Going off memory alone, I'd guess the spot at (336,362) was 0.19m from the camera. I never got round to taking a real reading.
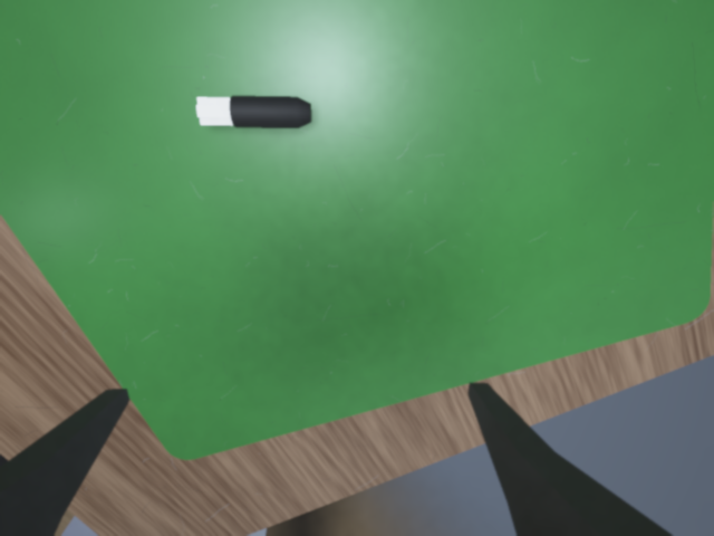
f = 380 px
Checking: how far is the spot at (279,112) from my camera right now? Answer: The depth is 0.17m.
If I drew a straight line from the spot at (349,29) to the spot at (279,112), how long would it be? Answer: Straight line: 0.05m.
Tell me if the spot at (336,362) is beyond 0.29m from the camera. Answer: No.
